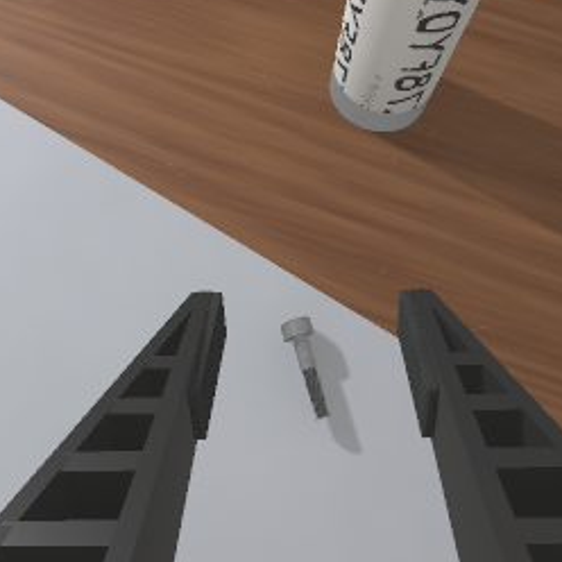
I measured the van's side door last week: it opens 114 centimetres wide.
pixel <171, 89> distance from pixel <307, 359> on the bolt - 14 centimetres
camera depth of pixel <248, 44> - 24 centimetres
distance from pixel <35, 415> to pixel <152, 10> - 19 centimetres
